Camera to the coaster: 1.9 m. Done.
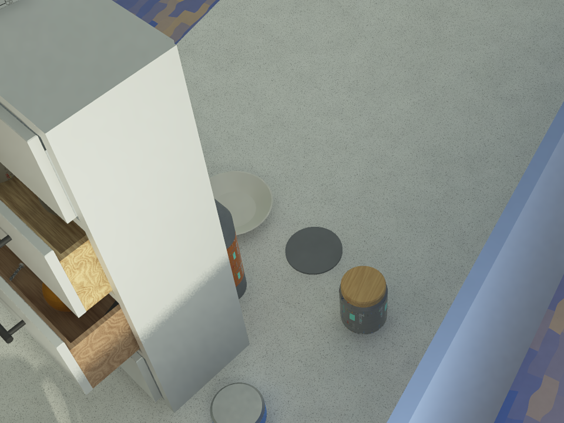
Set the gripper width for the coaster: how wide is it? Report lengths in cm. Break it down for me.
Distance = 190.0 cm (from the question)
Edges: (285, 250), (342, 250)
Span in pixels = 342 - 285 = 57 px
Focal length ≈ 790 px
True span = distance * span in pixels / focal length = 190.0 * 57 / 790 = 13.7 cm
